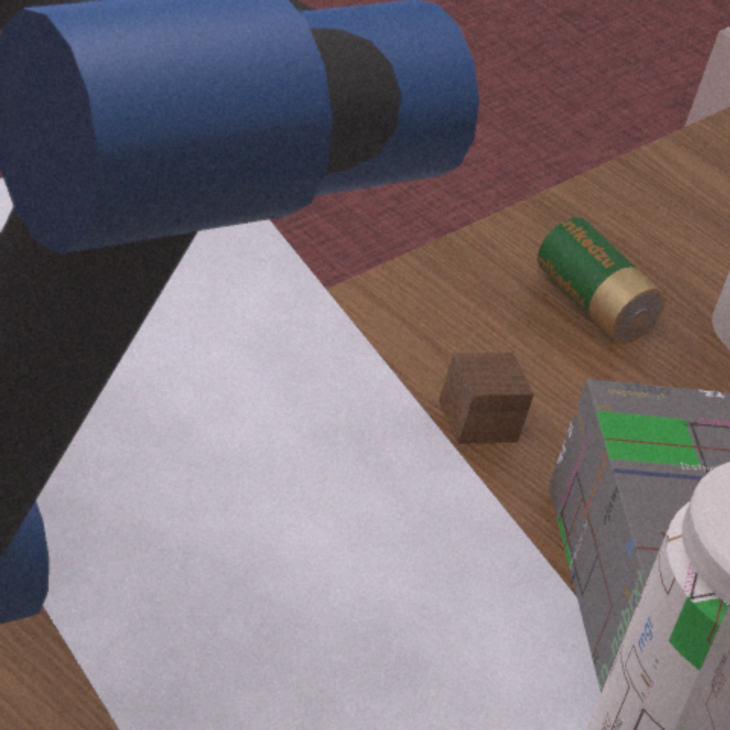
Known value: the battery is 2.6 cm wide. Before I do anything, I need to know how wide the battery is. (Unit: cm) 2.6 cm.
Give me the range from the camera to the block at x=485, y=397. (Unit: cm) 80.8 cm.
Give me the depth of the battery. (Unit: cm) 88.3 cm.
